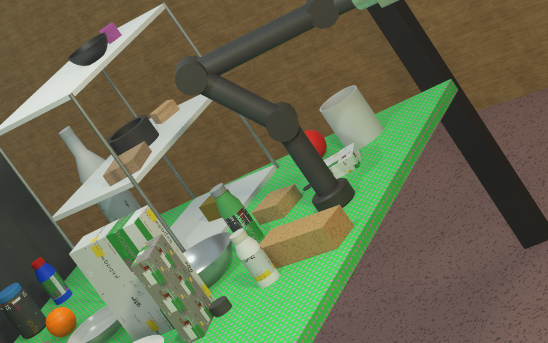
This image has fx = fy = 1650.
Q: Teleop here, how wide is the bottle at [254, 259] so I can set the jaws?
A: About 4 centimeters across.
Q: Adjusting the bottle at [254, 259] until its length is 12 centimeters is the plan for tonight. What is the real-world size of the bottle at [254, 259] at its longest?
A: I make the bottle at [254, 259] about 11 centimeters.
